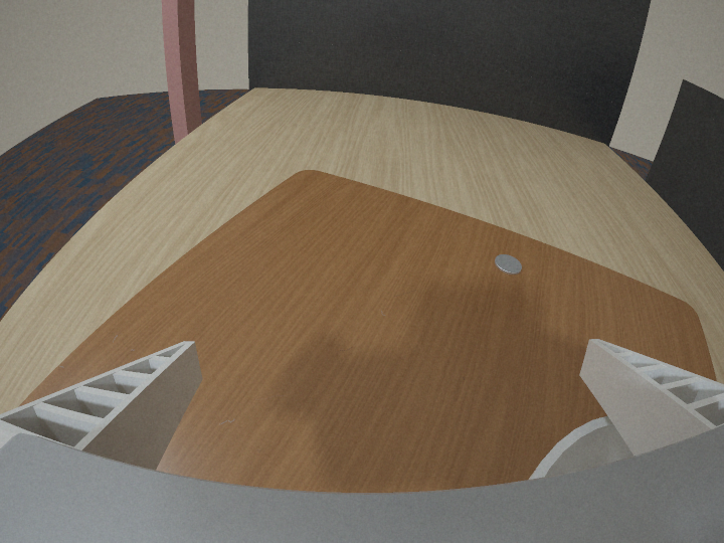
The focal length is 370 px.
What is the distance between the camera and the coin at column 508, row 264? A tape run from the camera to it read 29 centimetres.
29 centimetres
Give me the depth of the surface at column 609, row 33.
approximately 51.4 centimetres
